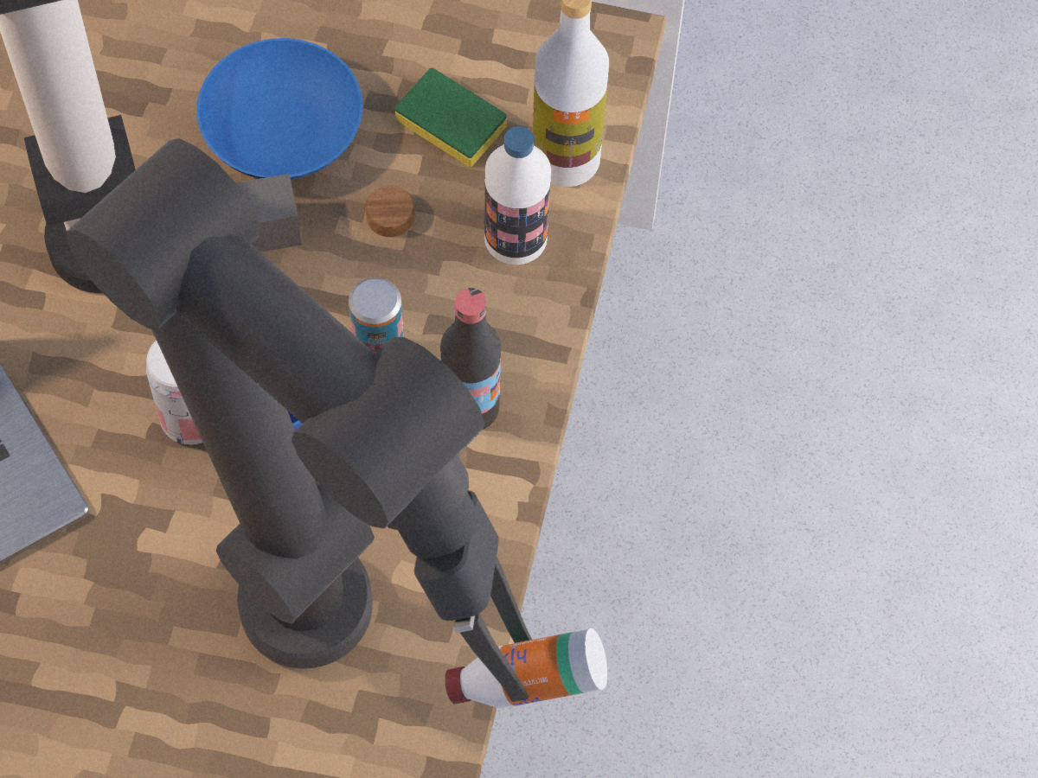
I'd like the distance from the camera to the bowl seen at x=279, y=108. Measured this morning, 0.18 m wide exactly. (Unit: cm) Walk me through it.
Physical span = 18.0 cm (your figure)
Endpoints: (196, 108), (362, 108)
Apparent span = 362 - 196 = 166 px
Focal length: about 2370 px
Distance = focal length * physical span / apparent span = 2370 * 18.0 / 166 = 257.0 cm
